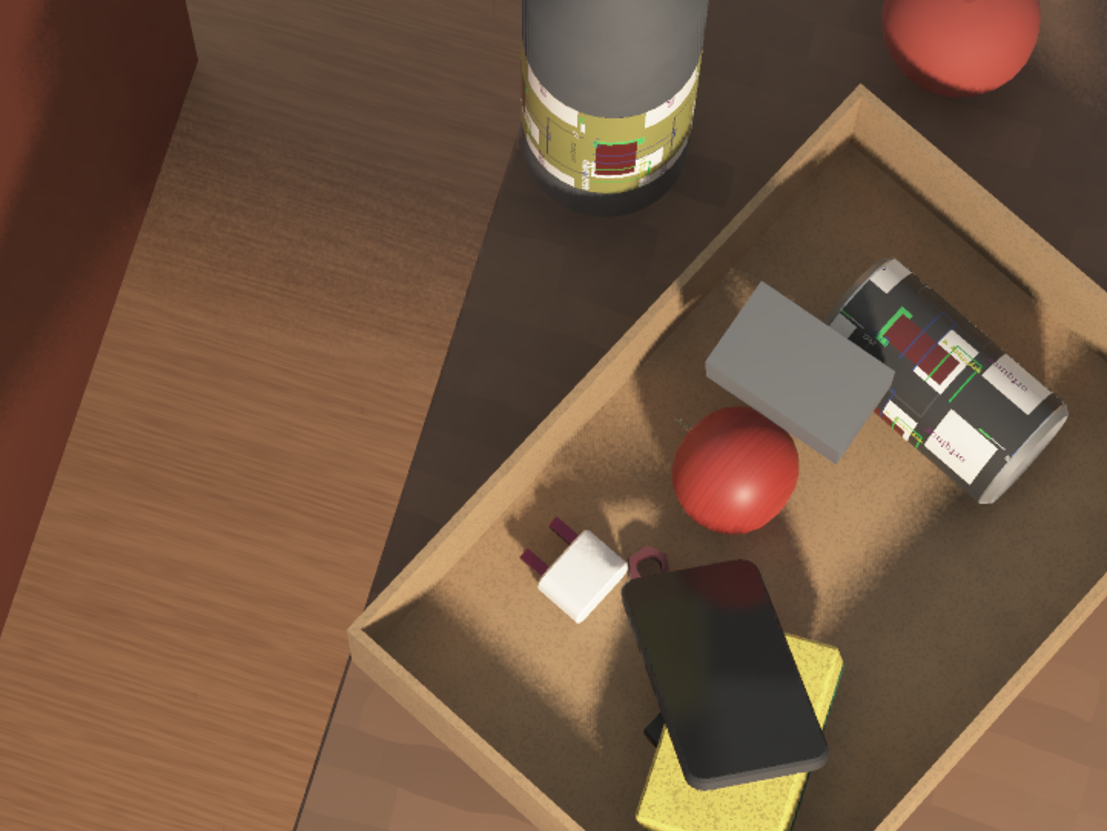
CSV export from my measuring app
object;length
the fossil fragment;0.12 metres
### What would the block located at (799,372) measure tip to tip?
Approximately 0.08 metres

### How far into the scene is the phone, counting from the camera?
Approximately 1.99 metres

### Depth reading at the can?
Approximately 2.04 metres

